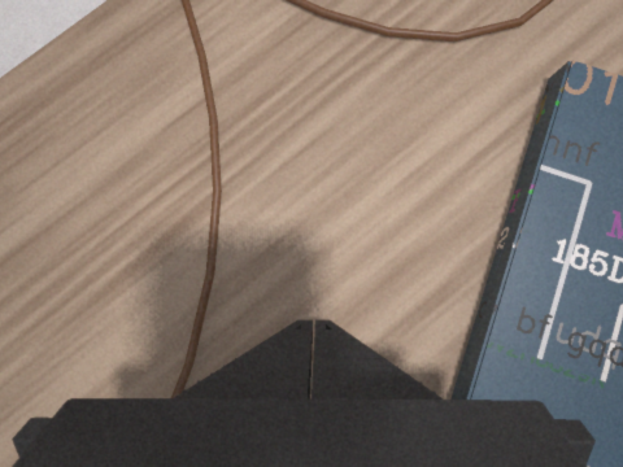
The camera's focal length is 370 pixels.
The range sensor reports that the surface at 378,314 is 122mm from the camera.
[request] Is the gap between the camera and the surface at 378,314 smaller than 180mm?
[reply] yes
